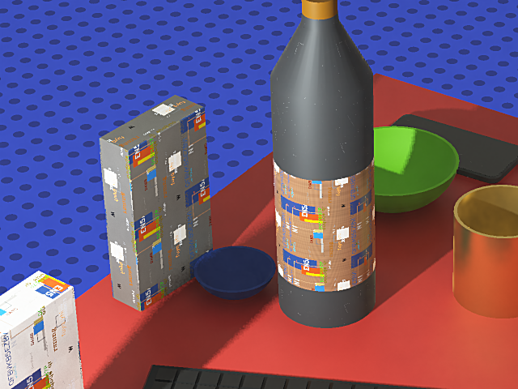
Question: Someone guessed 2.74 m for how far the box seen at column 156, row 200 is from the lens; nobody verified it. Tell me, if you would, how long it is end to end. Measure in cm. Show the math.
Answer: Depth ≈ 201.5 cm
Opposite edges: (150, 109), (166, 294)
Span in the image = √((166 − 150)² + (294 − 109)²) = 186 px
Focal length ≈ 2240 px
True span = depth × span in the image ÷ focal length = 201.5 × 186 ÷ 2240 = 16.7 cm
